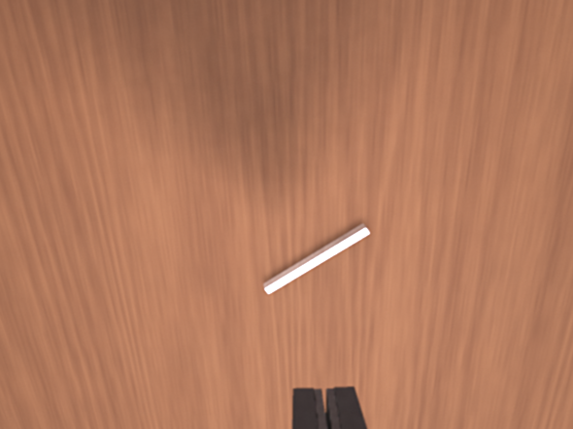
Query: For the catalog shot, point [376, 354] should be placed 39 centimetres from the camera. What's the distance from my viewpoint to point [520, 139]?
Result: Roughly 17.4 centimetres from the viewpoint.
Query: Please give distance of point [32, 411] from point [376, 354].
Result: It's about 19.9 centimetres.
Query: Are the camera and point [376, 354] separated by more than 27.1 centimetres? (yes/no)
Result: No
